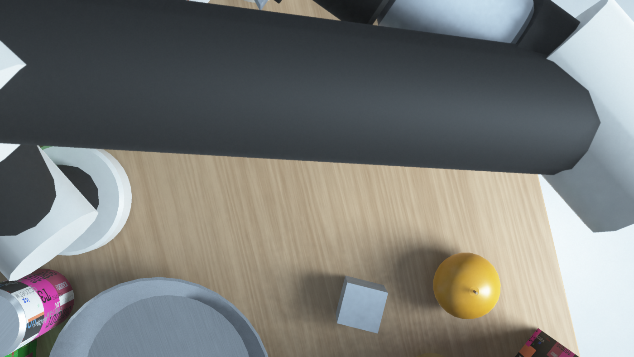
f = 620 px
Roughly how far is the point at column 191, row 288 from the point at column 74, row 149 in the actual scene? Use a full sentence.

Taking depth into account, the point at column 191, row 288 and the point at column 74, row 149 are 19.1 cm apart.

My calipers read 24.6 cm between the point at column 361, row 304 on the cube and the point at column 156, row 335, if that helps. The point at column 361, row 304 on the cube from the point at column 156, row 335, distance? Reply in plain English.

Straight-line distance, the point at column 361, row 304 on the cube to the point at column 156, row 335: 24.6 cm.

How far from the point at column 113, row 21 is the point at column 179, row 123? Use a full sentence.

The straight-line distance between the point at column 179, row 123 and the point at column 113, row 21 is 5.2 cm.

